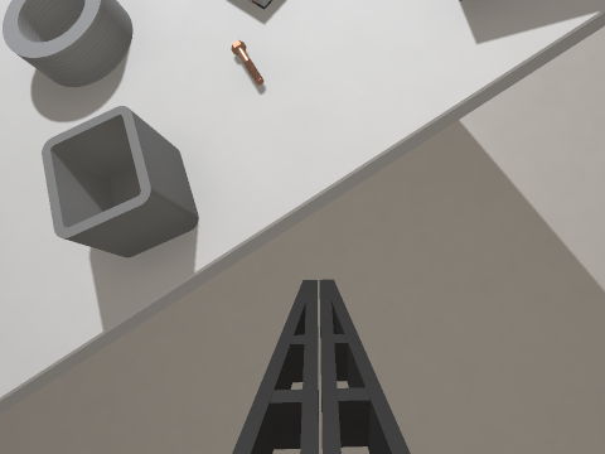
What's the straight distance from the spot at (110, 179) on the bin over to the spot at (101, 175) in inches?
0.4
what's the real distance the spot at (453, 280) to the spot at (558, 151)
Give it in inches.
18.8
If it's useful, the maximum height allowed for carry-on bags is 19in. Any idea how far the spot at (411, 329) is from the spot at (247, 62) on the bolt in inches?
35
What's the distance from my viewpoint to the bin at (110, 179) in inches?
16.1
